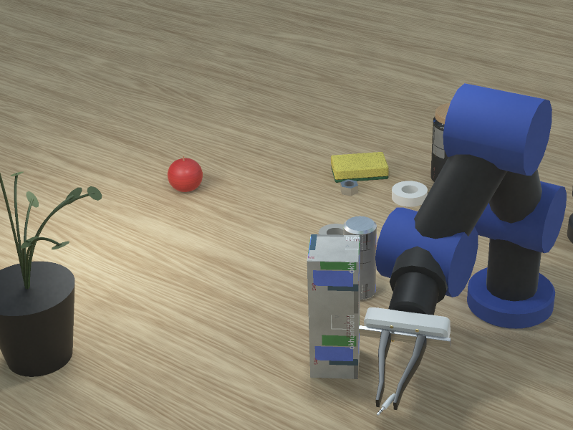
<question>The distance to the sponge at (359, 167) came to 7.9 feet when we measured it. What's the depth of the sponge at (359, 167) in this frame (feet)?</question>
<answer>7.9 feet</answer>
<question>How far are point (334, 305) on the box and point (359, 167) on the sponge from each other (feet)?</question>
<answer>2.5 feet</answer>
